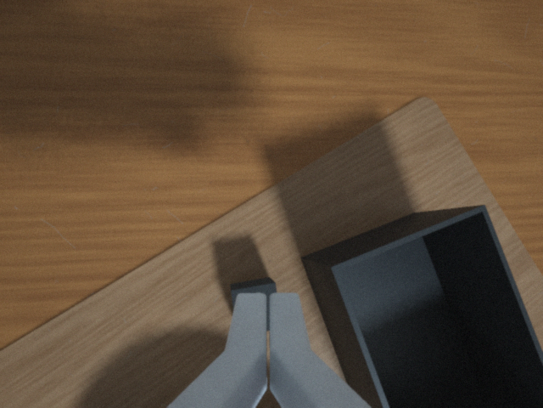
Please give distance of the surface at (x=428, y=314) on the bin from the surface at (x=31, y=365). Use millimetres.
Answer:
Around 226 mm, point to point.
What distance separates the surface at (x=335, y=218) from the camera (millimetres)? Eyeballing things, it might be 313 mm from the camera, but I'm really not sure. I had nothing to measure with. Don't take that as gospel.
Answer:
The depth is 207 mm.
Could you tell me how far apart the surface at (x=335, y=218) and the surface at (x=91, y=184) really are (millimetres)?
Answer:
The distance is about 144 mm.
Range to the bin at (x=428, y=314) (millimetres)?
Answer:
It's about 206 mm away.
